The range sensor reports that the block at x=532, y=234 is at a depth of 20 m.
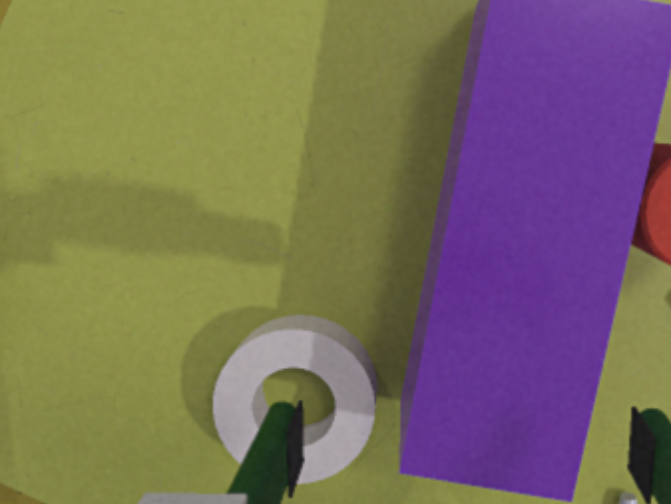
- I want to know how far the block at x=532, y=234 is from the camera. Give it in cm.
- That 20 m doesn't fit this picture. I'd estimate 19.9 centimetres.
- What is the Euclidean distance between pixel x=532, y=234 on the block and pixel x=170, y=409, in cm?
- 17 centimetres.
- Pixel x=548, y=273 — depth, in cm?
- 20.1 centimetres.
